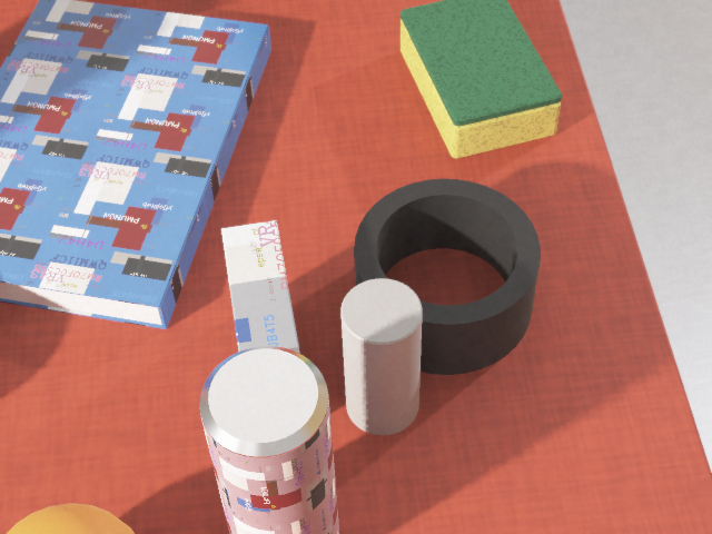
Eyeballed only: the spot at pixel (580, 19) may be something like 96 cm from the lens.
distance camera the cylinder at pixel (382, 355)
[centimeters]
56.7
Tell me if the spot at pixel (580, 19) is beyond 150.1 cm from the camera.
yep
